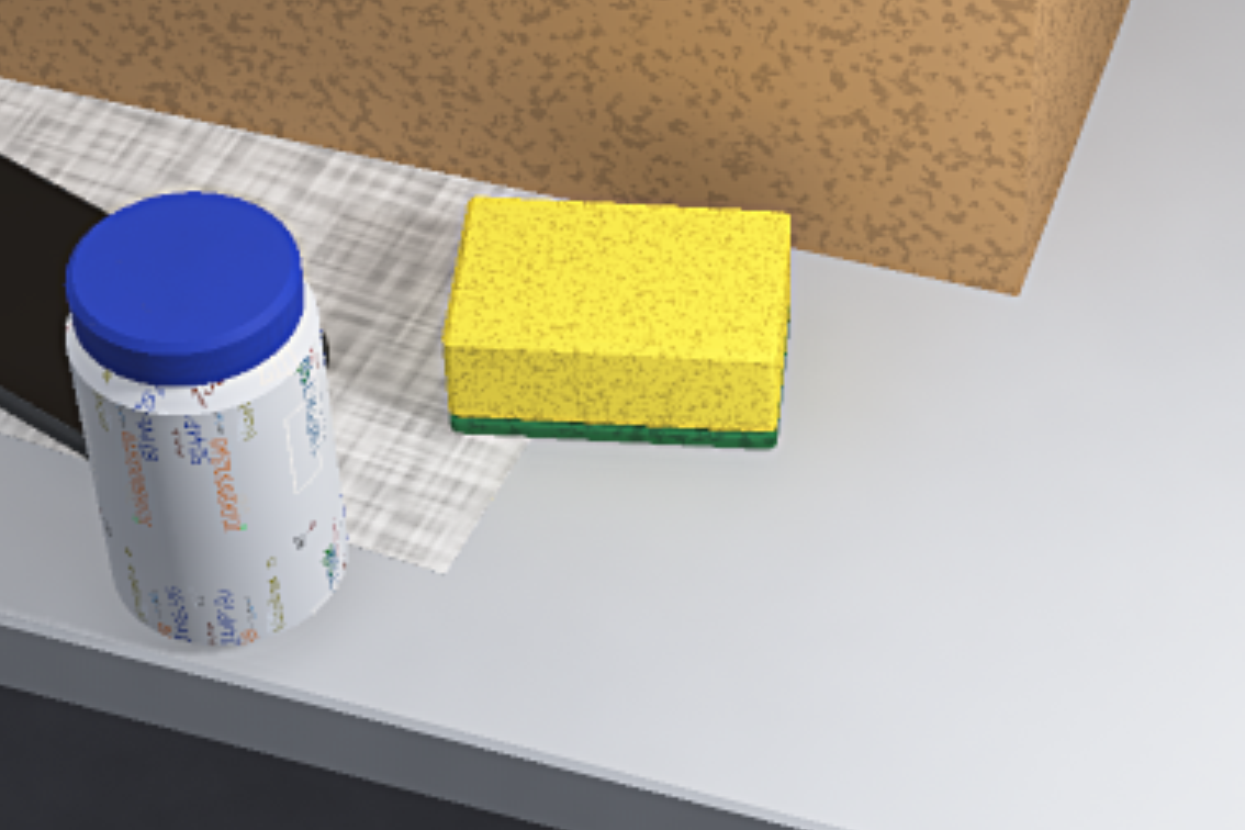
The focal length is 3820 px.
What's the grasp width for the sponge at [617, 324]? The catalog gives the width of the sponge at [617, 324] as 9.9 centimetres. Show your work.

True span ≈ 9.9 cm (as stated)
So the width is 9.9 cm.
